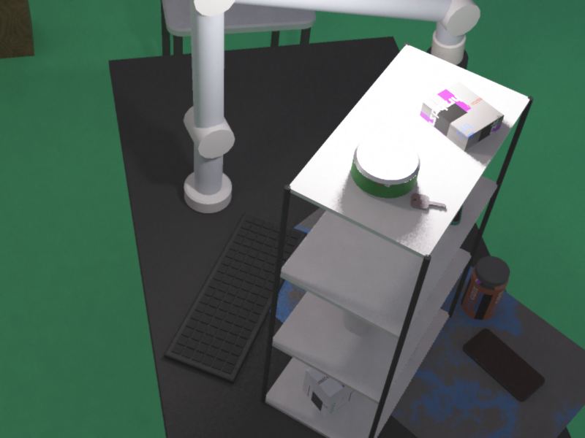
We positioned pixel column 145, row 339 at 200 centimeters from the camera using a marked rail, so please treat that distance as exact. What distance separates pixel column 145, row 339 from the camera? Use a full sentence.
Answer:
The camera sees pixel column 145, row 339 at a depth of 200 centimeters.
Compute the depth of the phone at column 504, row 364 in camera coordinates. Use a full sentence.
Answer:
The camera sees the phone at column 504, row 364 at a depth of 130.9 centimeters.
